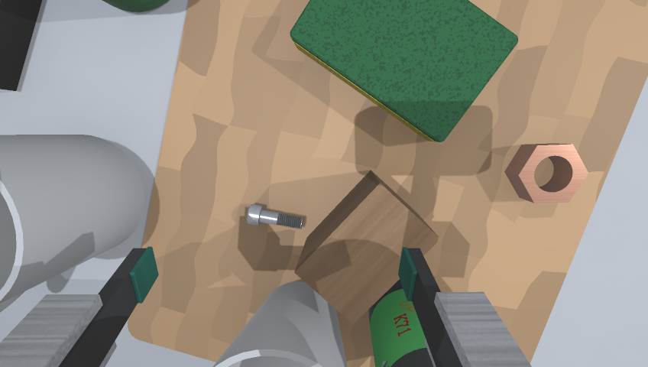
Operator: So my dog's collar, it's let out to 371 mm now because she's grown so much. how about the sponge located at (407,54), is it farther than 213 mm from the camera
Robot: no
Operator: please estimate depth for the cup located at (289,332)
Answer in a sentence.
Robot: The cup located at (289,332) sits 151 mm from the camera.
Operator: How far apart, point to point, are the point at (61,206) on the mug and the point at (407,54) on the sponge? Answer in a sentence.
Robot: The segment joining the point at (61,206) on the mug and the point at (407,54) on the sponge has a length of 182 mm.
